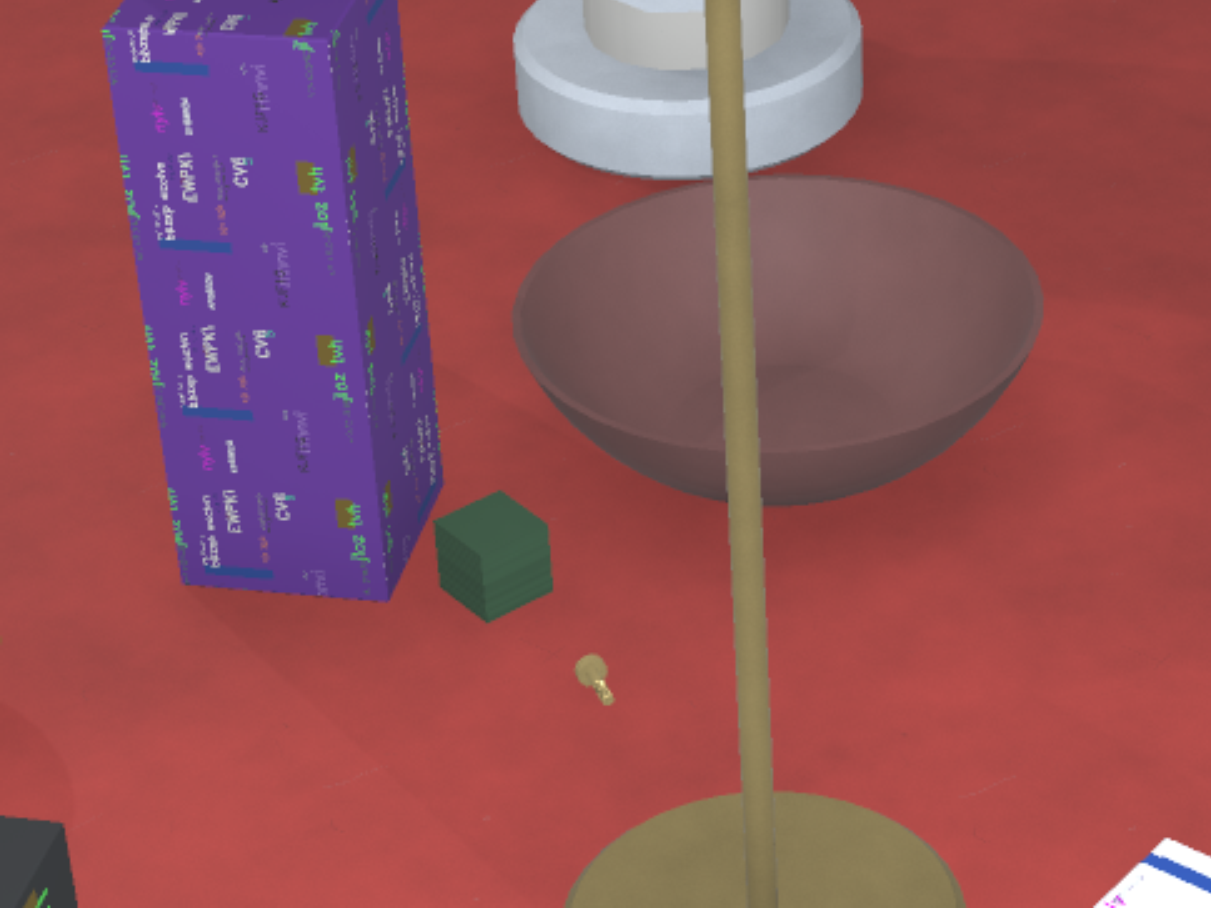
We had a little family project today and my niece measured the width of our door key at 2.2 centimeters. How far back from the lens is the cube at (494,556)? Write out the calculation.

Real span ≈ 3.9 cm
Endpoints: (441, 580), (546, 532)
Span in pixels = sqrt((546 - 441)^2 + (580 - 532)^2) = 115 px
Focal length ≈ 3660 px
Distance = focal length * real span / span in pixels = 3660 * 3.9 / 115 = 124.1 cm
